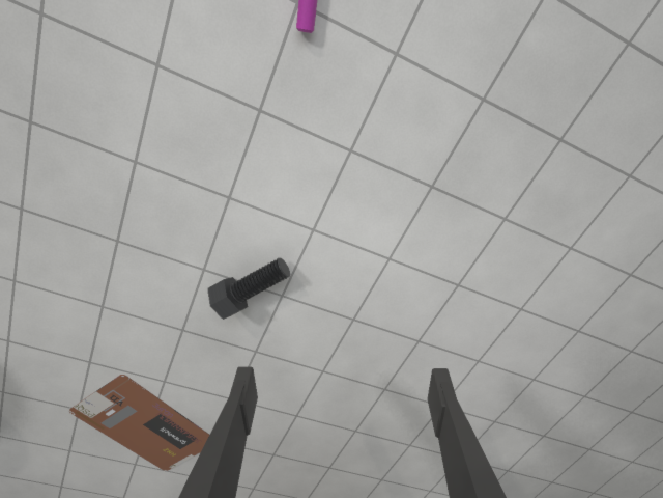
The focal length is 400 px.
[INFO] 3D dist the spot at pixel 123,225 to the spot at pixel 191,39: 9.6 cm
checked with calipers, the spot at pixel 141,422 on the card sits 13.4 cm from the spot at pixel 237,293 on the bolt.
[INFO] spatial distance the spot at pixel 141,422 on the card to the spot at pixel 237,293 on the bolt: 13.4 cm
